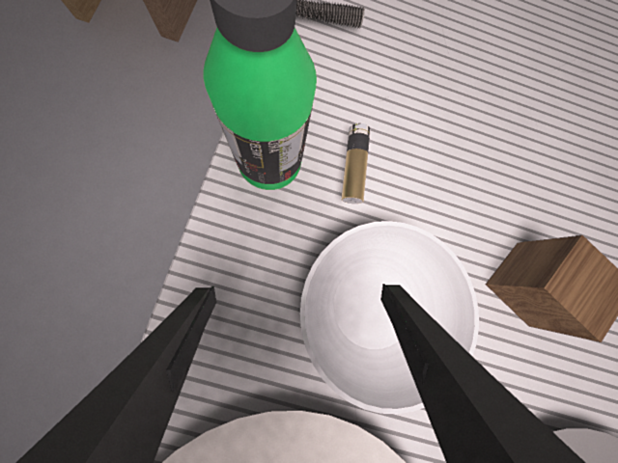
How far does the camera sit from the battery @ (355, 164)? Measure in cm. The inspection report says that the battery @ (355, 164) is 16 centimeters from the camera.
16 centimetres
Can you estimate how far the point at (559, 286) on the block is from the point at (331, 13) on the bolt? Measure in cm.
21.4 centimetres
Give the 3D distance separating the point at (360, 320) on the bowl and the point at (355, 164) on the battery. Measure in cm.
9.6 centimetres
